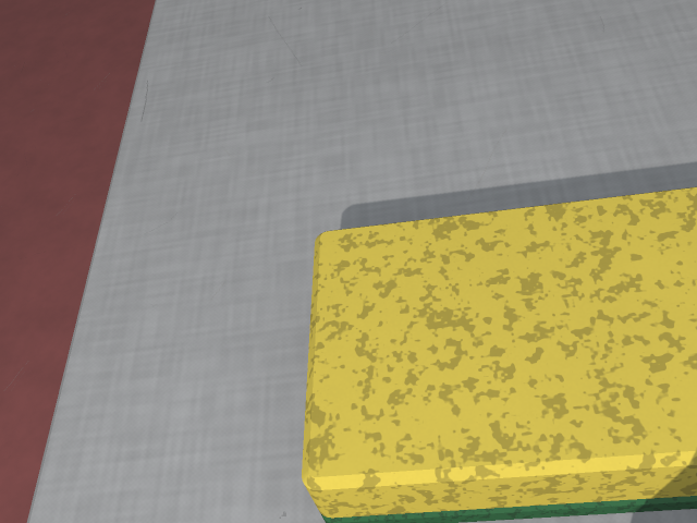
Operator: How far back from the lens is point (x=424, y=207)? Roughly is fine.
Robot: around 0.24 metres
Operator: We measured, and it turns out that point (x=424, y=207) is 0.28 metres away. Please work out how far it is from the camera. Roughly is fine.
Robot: 0.28 metres
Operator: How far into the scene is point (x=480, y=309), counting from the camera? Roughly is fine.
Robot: around 0.21 metres
